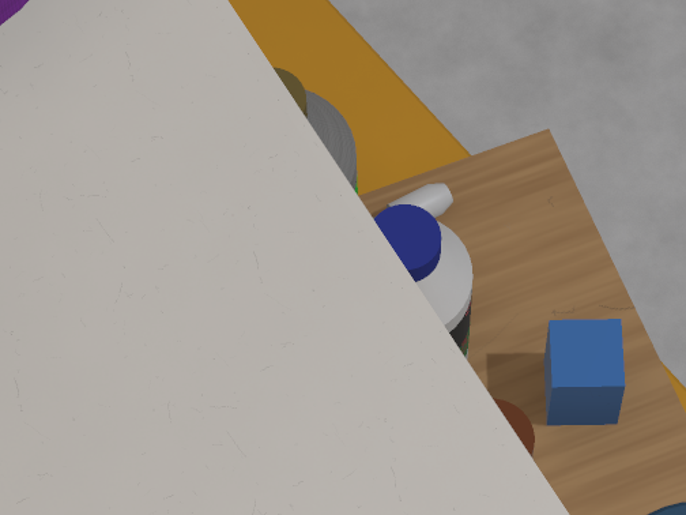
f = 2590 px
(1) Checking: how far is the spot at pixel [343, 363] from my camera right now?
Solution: 0.725 metres
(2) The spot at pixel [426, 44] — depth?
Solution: 2.248 metres
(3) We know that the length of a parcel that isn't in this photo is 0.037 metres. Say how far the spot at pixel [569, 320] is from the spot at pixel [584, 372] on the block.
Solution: 0.025 metres
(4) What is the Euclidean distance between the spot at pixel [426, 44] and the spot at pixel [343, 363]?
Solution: 1.54 metres
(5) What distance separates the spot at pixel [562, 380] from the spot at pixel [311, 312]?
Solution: 0.393 metres
